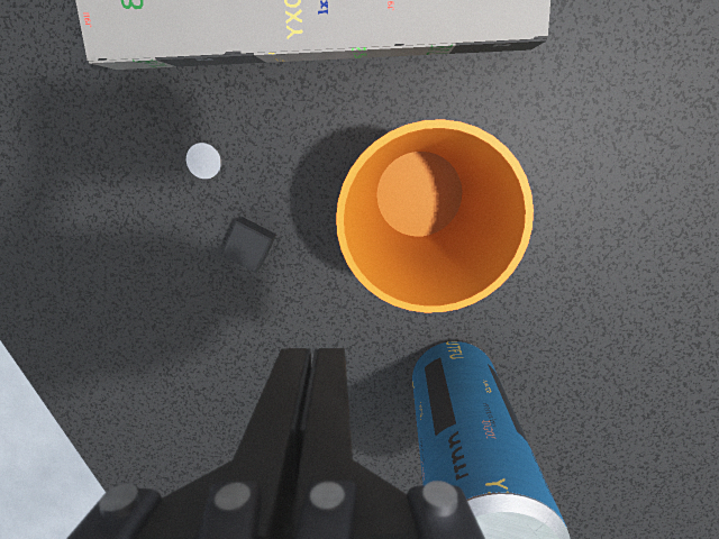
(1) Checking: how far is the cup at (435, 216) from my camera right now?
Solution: 26.1 cm
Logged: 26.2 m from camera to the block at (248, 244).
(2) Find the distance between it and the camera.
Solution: Roughly 26.2 cm. The 26.2 m figure must have the wrong number or unit.
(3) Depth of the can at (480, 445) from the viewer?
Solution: 18.9 cm
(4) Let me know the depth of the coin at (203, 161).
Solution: 26.2 cm
